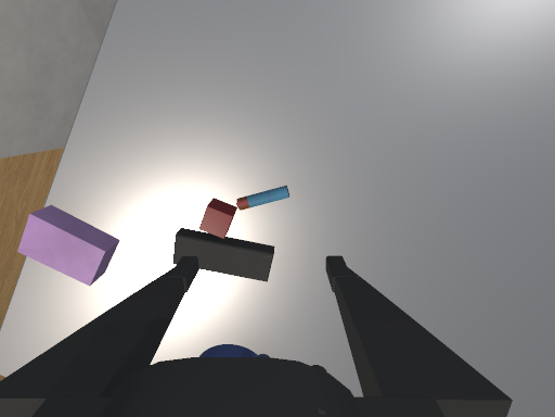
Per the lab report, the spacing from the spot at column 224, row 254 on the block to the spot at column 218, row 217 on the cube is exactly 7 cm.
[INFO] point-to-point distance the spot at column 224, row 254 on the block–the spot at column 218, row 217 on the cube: 7 cm
